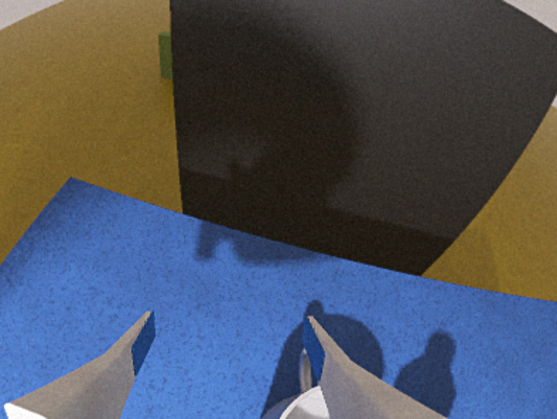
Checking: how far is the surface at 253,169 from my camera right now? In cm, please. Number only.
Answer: 72
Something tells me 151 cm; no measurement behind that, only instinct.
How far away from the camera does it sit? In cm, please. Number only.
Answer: 72
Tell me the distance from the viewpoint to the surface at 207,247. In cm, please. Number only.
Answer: 31
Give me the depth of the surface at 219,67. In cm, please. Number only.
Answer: 54
